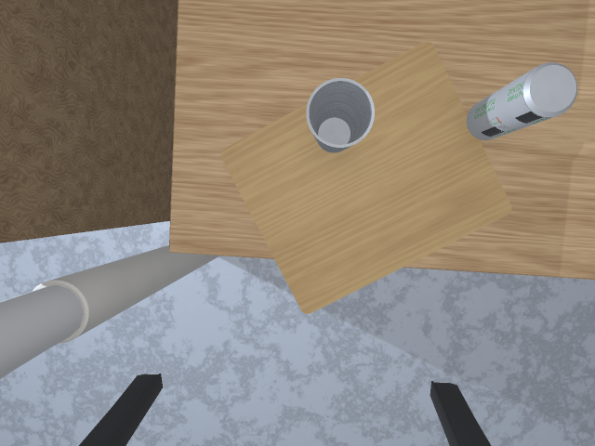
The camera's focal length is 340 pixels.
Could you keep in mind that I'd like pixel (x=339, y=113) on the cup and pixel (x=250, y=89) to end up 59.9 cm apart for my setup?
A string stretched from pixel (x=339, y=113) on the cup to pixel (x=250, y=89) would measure 13 cm.
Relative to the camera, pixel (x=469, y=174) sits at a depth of 46.4 cm.
